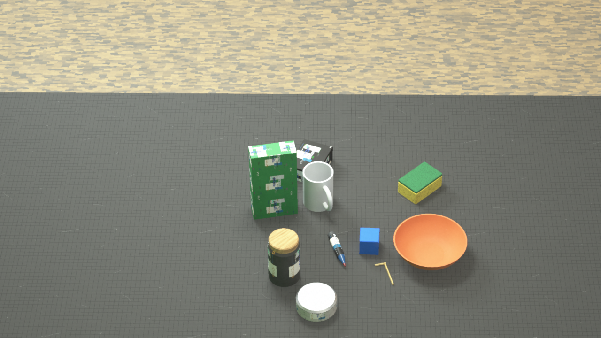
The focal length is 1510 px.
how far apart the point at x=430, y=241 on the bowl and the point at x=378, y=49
A string stretched from the point at x=430, y=241 on the bowl to the point at x=378, y=49 would measure 6 ft.
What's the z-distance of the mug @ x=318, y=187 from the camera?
Seen from the camera, the mug @ x=318, y=187 lies at a depth of 11 ft.
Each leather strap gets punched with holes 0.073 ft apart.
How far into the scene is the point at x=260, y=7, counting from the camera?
The point at x=260, y=7 has a depth from the camera of 17 ft.
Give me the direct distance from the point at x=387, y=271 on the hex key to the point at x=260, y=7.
In the real scene, the point at x=387, y=271 on the hex key and the point at x=260, y=7 are separated by 7 ft, point to point.
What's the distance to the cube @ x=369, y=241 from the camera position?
Measured from the camera, the cube @ x=369, y=241 is 11 ft away.
